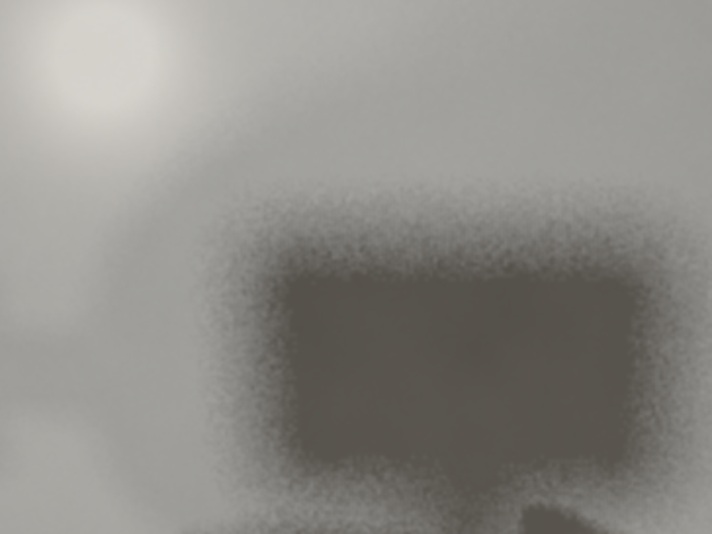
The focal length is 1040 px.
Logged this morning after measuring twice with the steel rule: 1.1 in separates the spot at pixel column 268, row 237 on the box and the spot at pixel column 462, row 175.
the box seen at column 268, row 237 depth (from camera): 5.7 in
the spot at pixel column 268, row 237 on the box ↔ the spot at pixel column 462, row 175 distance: 1.1 in
